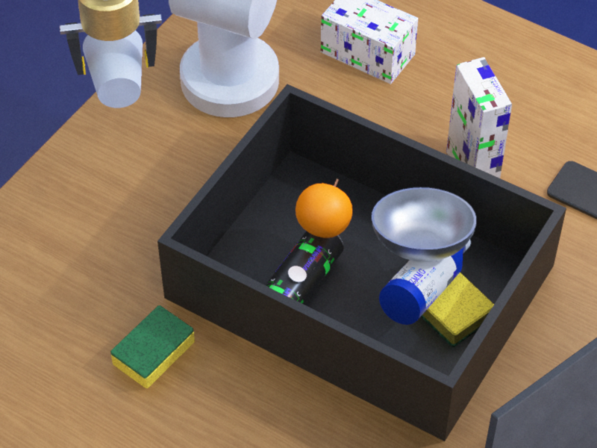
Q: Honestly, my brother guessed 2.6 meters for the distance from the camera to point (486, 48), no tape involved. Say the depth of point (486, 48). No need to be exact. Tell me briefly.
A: Around 2.2 meters.
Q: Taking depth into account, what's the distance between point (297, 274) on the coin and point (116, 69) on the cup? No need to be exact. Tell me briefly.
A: That's roughly 0.4 meters.
